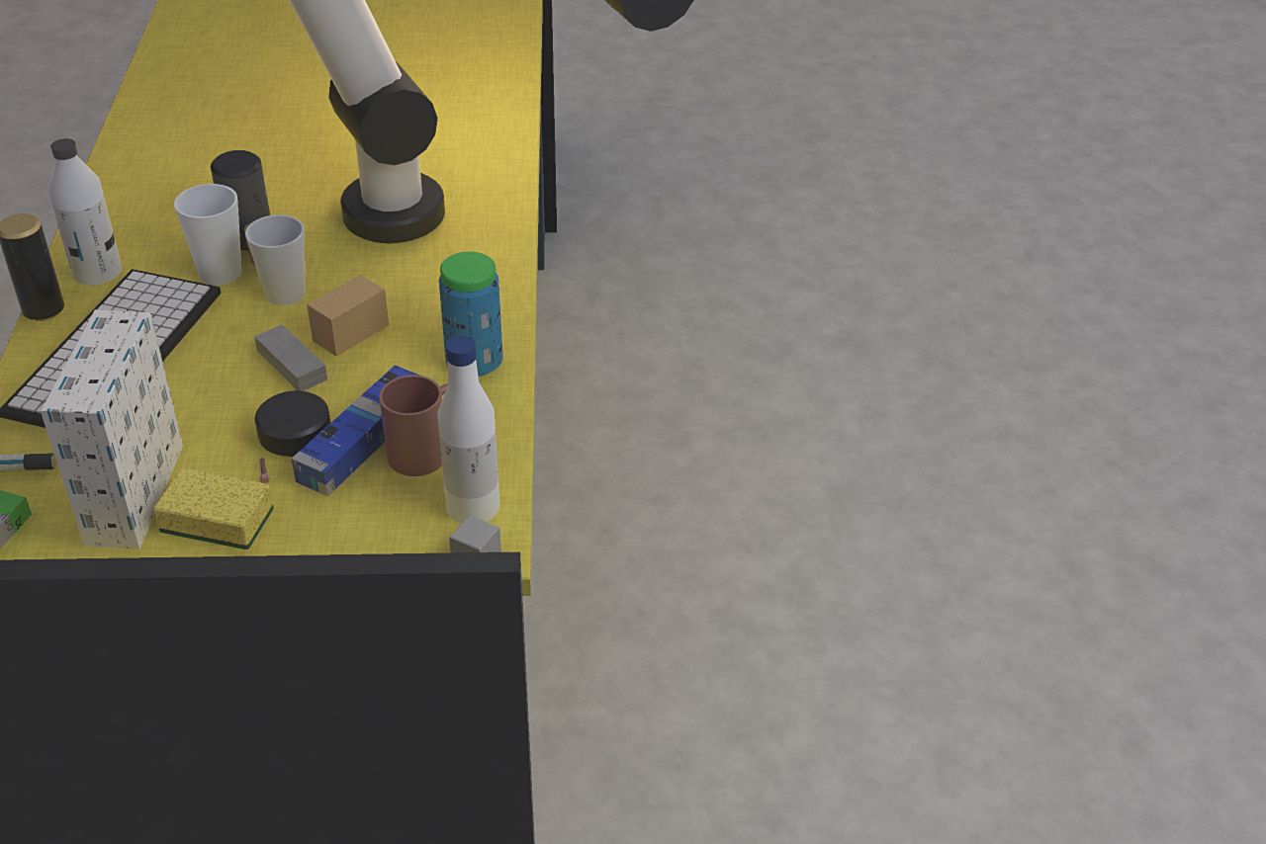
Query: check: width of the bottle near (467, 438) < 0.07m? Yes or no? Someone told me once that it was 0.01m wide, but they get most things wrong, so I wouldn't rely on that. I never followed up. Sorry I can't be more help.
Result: Yes.
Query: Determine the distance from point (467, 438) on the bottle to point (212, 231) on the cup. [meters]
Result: 0.57m.
